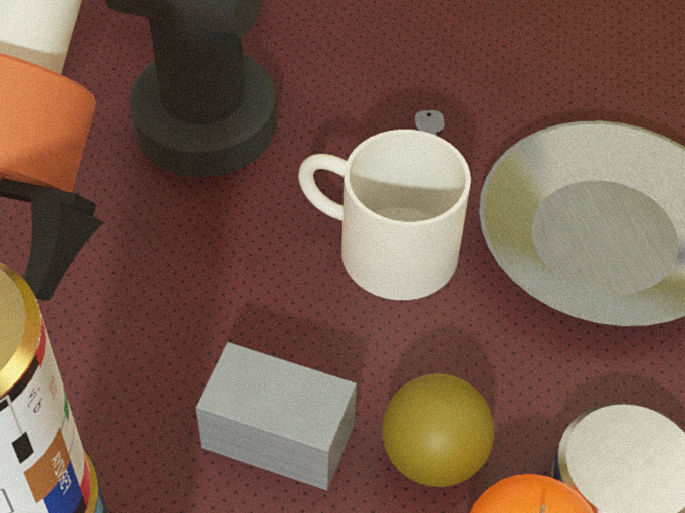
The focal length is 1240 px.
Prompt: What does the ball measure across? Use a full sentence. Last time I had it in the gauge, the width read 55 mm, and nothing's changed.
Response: For the ball, the width is 55 mm.

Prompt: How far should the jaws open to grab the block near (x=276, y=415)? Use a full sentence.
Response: The physical width of the block near (x=276, y=415) comes out to 78 mm.

